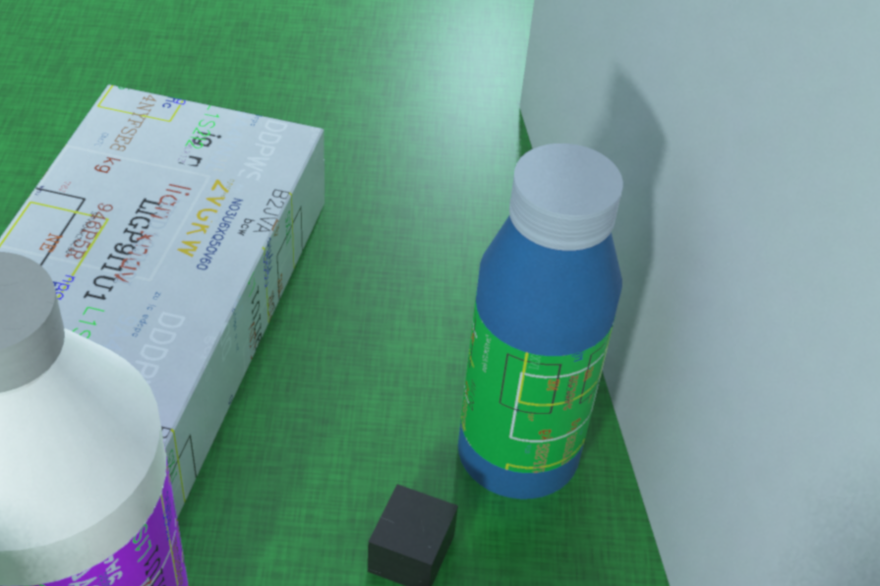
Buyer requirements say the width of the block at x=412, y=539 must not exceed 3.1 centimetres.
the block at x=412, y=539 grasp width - 2.3 centimetres
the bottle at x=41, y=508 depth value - 27.8 centimetres
